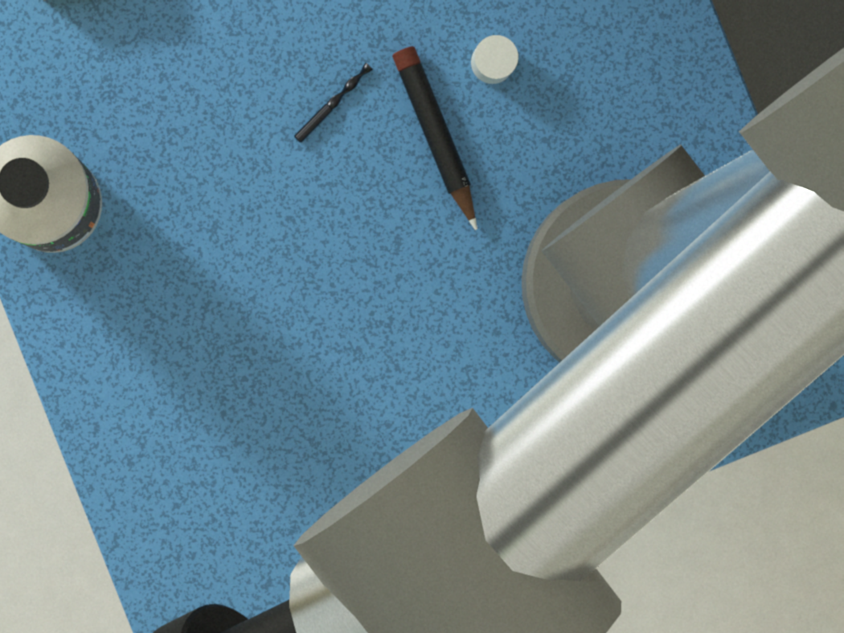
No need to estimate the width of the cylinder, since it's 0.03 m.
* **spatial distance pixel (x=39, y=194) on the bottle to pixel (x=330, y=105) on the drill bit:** 0.23 m
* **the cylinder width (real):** 0.03 m
